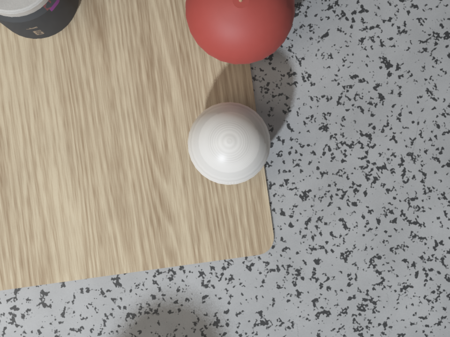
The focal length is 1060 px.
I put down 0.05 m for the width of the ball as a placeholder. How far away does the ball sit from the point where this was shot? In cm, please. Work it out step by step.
Real span ≈ 5.6 cm
Edges: (199, 114), (258, 172)
Span in pixels = √((258 − 199)² + (172 − 114)²) = 83 px
Depth = focal length × real span ÷ span in pixels = 1060 × 5.6 ÷ 83 = 71.5 cm
